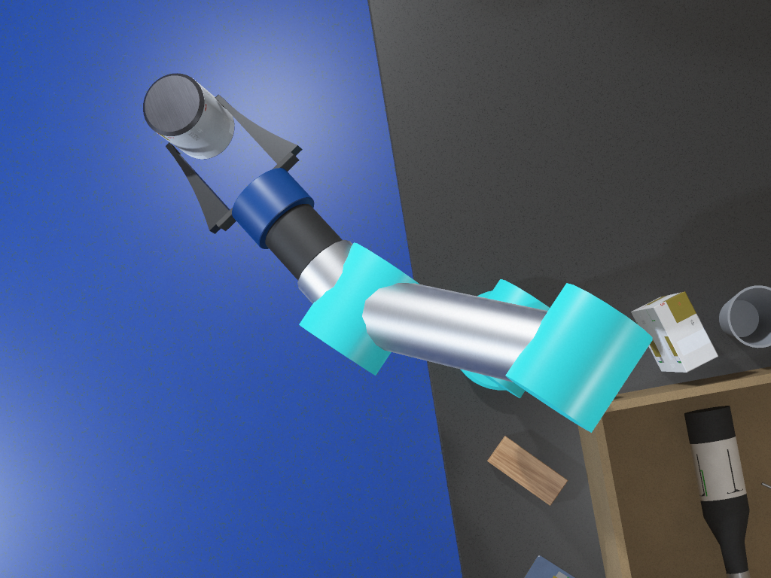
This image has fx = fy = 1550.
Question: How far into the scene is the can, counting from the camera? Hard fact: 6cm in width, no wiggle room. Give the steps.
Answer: Real span = 6.0 cm (your figure)
Edge pixels: (169, 140), (209, 92)
Span in the image = sqrt((209 - 169)^2 + (140 - 92)^2) = 62 px
Depth = focal length * real span / span in the image = 1550 * 6.0 / 62 = 150.0 cm
